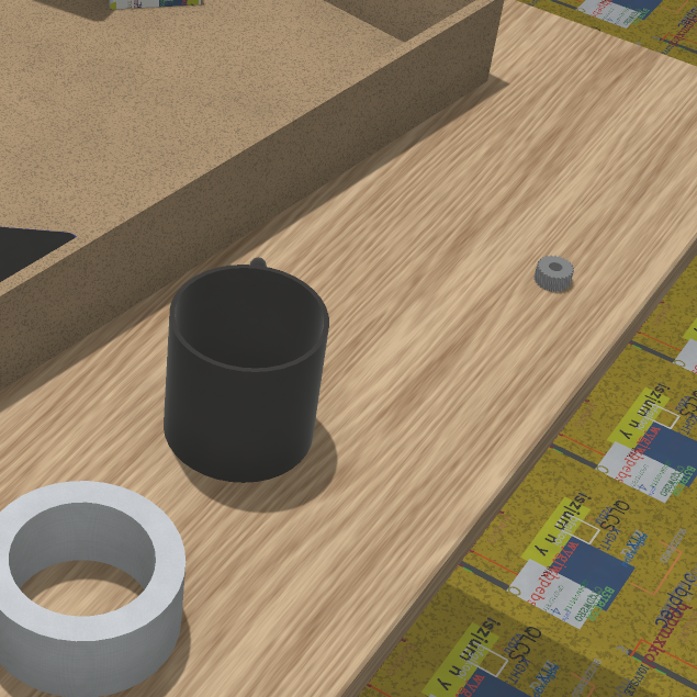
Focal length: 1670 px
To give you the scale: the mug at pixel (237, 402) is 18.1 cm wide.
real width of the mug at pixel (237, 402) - 18.1 cm.
